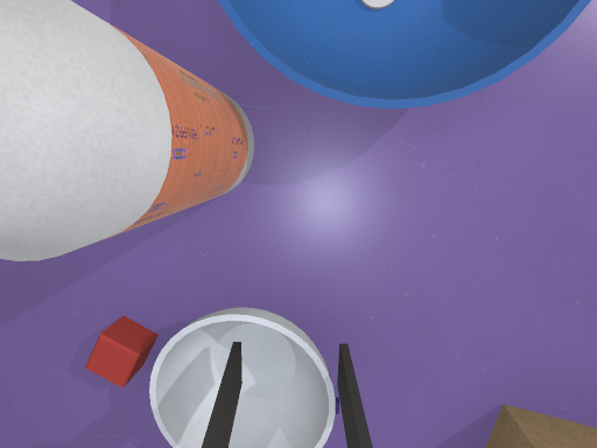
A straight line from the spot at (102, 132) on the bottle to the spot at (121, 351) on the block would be 0.151 m long.
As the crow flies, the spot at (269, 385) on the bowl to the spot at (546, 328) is 0.149 m.
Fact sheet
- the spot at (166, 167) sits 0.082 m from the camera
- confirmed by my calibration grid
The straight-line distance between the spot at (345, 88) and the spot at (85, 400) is 0.231 m.
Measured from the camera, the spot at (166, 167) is 0.082 m away.
